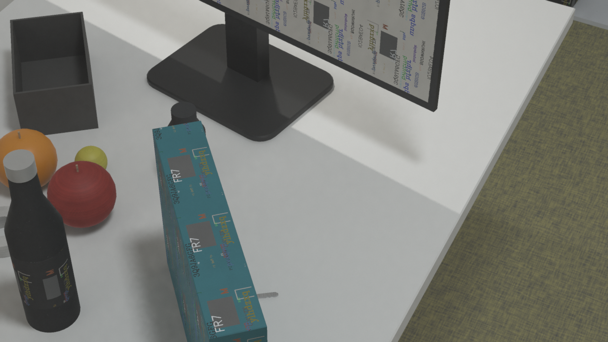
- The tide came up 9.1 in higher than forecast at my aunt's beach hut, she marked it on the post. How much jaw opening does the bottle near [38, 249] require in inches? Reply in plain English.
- It's about 2.3 in across.
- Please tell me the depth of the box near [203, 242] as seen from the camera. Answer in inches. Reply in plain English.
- The depth is 41 in.
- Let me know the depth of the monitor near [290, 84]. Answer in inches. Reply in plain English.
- About 60 in from the camera.
